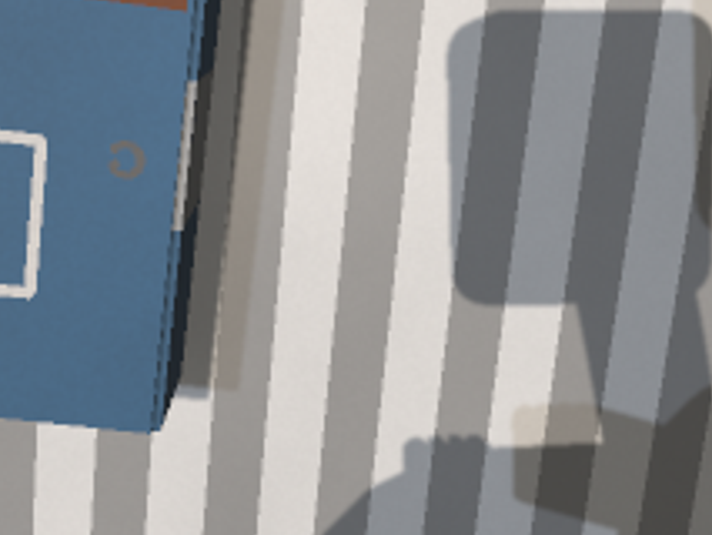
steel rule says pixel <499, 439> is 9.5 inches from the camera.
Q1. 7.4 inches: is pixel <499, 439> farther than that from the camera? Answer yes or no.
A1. yes

